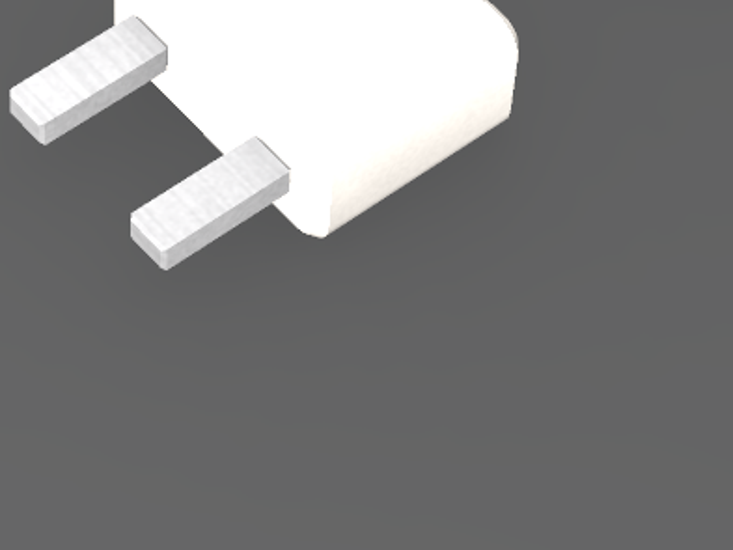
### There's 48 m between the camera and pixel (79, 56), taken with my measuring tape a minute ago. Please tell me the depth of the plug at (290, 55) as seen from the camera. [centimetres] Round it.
47 cm.

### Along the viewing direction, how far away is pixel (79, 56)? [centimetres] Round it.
48 m can't be right. It looks like about 48 cm.

